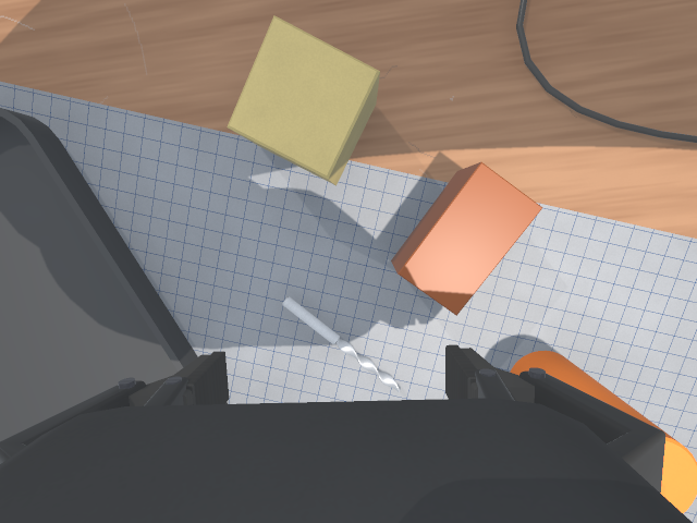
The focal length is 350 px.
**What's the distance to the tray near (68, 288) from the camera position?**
~19.4 centimetres

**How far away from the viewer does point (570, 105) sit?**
~17 centimetres

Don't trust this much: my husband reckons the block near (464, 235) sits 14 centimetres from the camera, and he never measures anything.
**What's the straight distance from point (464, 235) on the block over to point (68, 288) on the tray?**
~21.1 centimetres

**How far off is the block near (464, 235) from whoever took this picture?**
~14.6 centimetres

